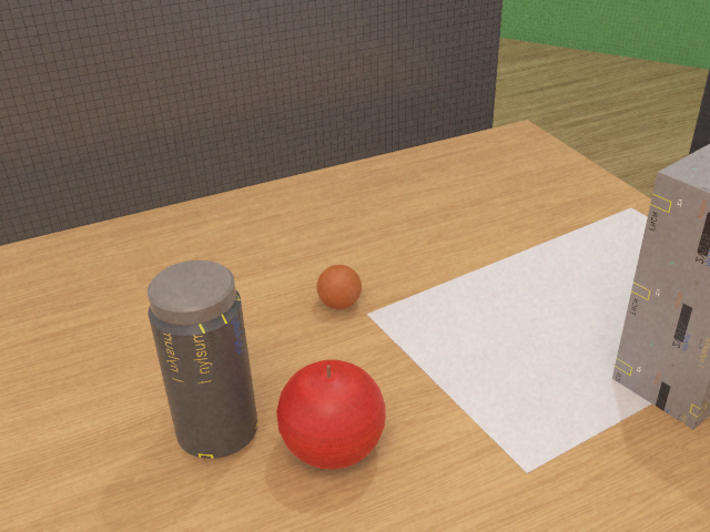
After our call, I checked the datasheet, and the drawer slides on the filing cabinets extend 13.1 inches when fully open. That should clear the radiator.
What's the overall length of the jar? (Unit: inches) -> Roughly 6.1 inches.
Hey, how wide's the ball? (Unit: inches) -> Around 1.6 inches, I'd say.
